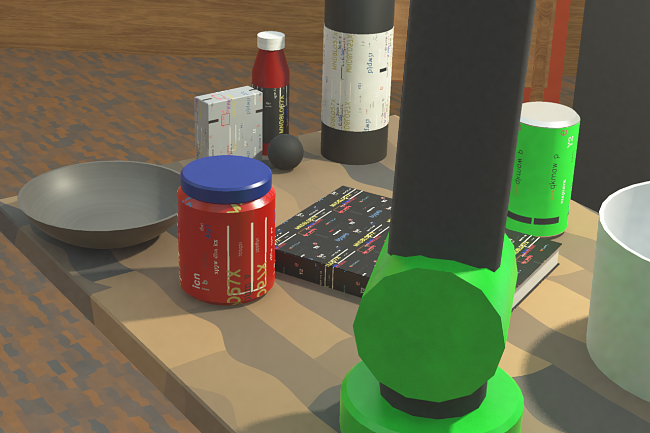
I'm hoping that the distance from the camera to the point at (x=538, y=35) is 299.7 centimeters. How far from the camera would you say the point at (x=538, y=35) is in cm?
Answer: 251.8
